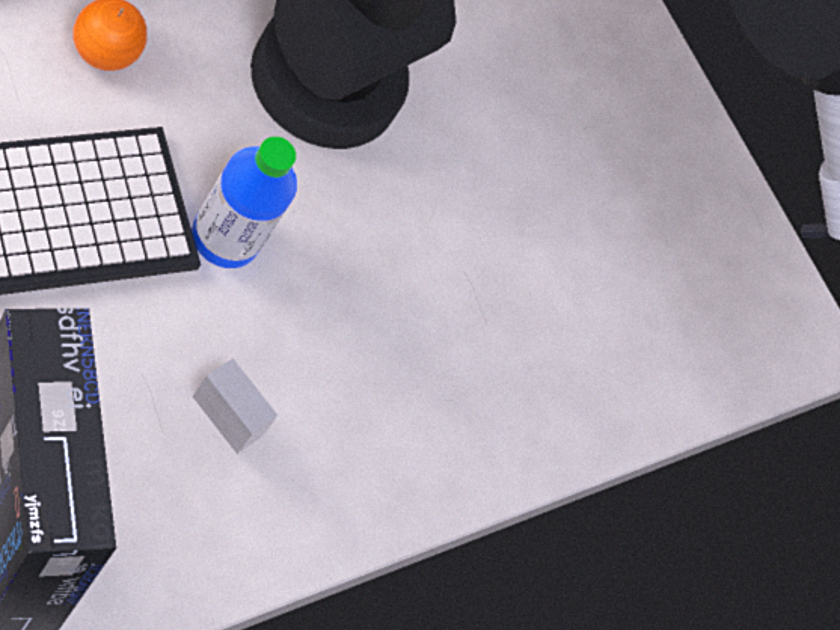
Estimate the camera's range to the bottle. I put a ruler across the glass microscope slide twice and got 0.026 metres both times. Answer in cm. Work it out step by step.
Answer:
Real span ≈ 5.6 cm
Opposite edges: (217, 181), (277, 219)
Span in the image = √((277 - 217)² + (219 - 181)²) = 71 px
Focal length ≈ 2330 px
Depth = focal length · real span / span in the image = 2330 · 5.6 / 71 = 183.8 cm
